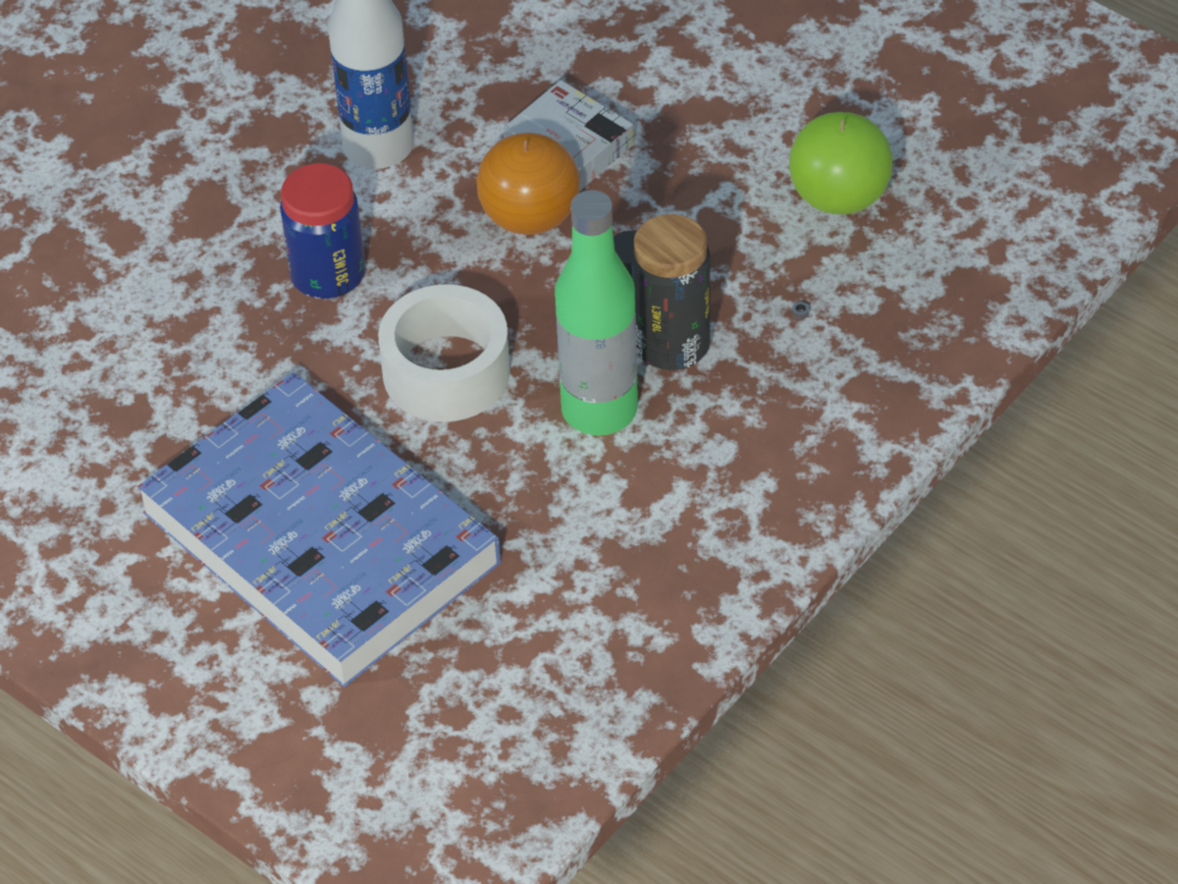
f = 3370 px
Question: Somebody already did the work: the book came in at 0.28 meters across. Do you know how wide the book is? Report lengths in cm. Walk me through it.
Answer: Real size ≈ 28.0 cm (as stated)
So the width is 28.0 cm.
